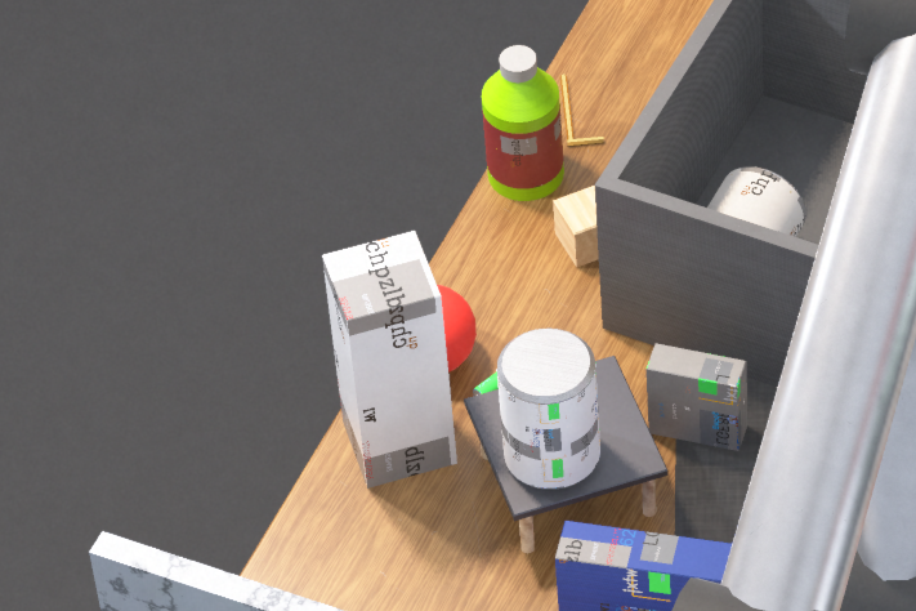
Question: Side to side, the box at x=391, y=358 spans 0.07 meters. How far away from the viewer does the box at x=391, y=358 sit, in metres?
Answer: 2.69

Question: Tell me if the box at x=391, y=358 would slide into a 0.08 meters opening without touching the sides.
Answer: Yes.

